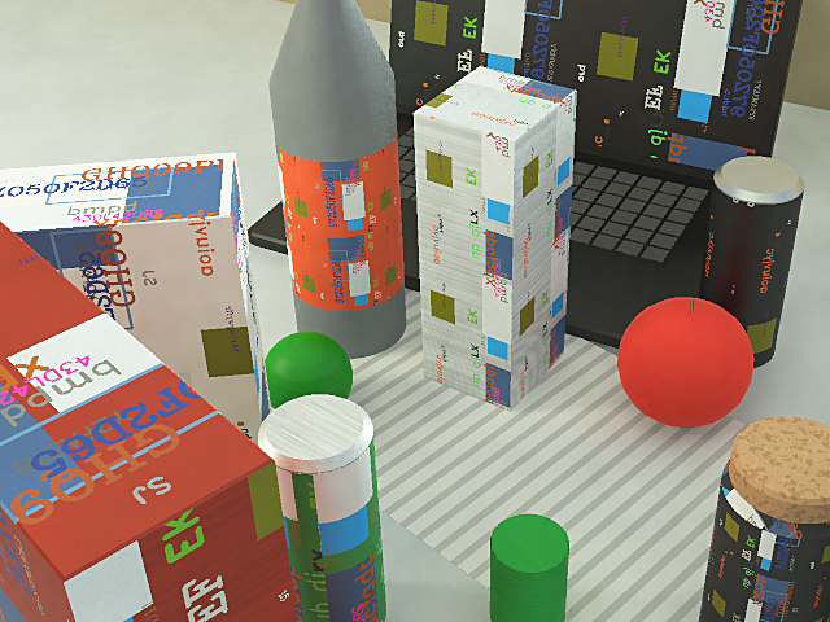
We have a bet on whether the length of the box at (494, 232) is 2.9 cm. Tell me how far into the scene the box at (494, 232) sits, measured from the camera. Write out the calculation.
Real span ≈ 20.5 cm
Edges: (481, 399), (497, 70)
Apparent span = √((497 − 481)² + (399 − 70)²) = 329 px
Focal length ≈ 1200 px
Distance = focal length × real span ÷ apparent span = 1200 × 20.5 ÷ 329 = 74.8 cm
